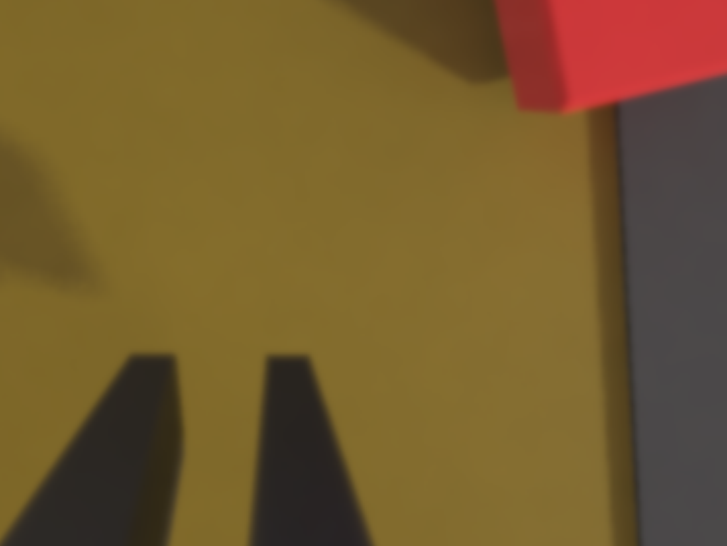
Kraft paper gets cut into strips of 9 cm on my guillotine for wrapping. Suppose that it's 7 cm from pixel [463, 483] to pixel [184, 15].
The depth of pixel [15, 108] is 11 cm.
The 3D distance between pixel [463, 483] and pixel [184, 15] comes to 7 cm.
